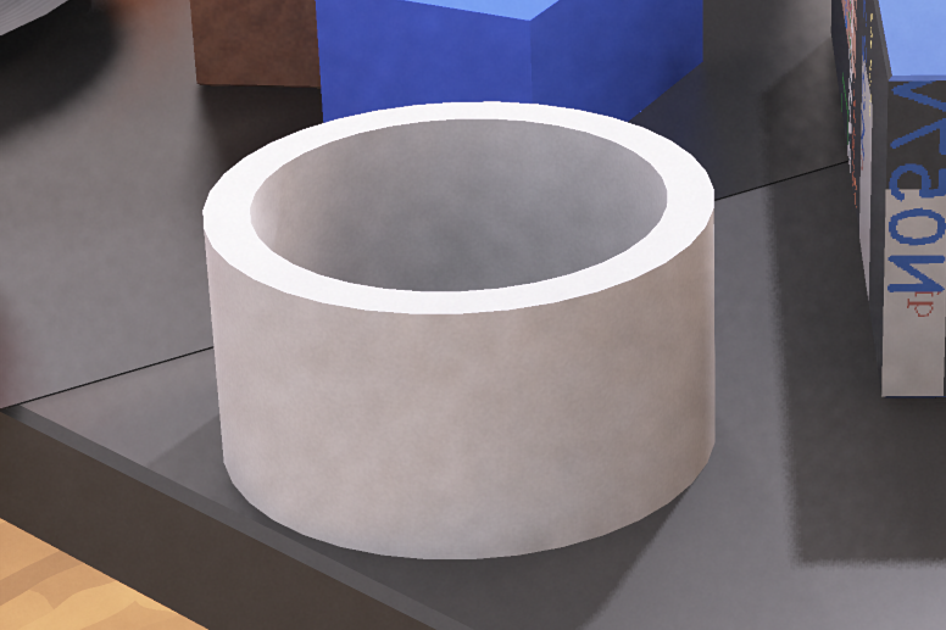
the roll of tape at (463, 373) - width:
9cm
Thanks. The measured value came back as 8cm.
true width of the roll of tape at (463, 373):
8cm
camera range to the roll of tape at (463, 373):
45cm
